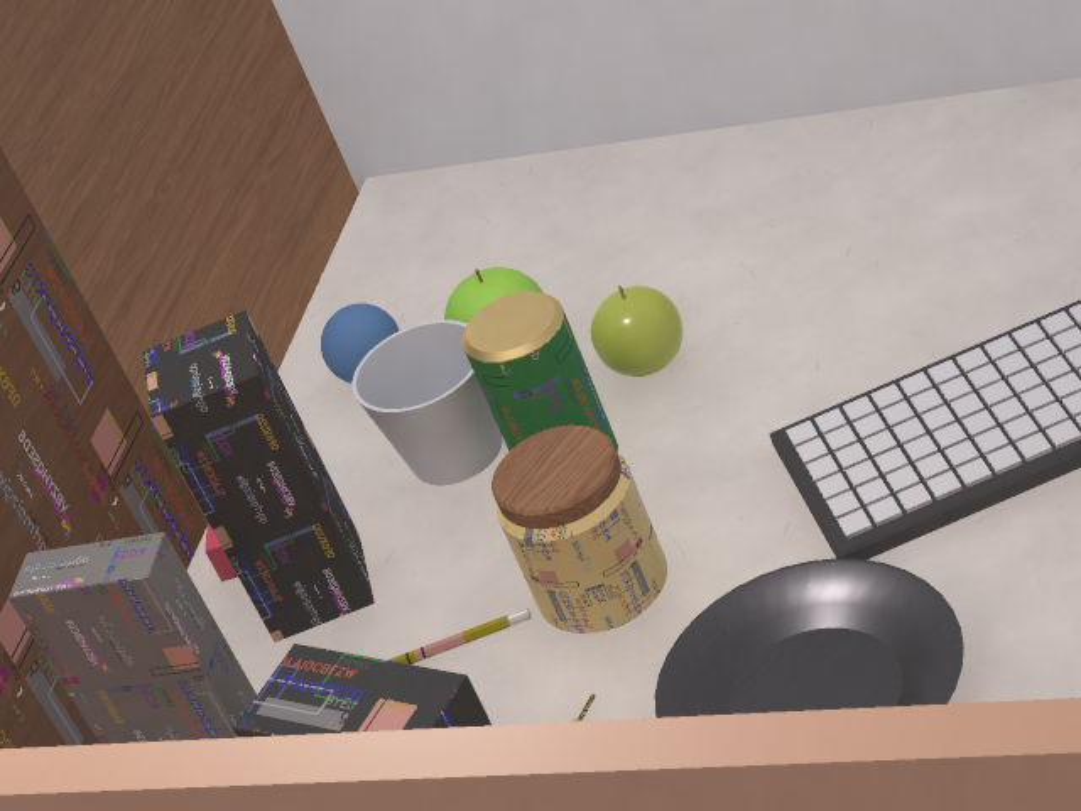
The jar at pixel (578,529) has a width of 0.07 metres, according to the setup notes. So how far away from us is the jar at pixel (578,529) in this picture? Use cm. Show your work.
Actual size ≈ 7.0 cm (your figure)
Edges: (515, 557), (640, 502)
Size in the image = sqrt((640 - 515)^2 + (557 - 502)^2) = 137 px
Focal length ≈ 2520 px
Distance = focal length * actual size / size in the image = 2520 * 7.0 / 137 = 128.8 cm
